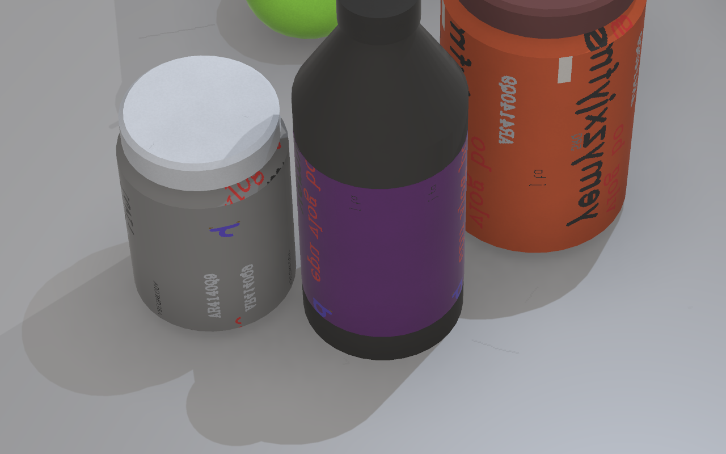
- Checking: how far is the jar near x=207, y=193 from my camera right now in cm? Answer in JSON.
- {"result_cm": 83}
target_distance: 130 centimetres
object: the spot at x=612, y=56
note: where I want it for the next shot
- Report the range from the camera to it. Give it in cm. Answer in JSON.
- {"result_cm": 84}
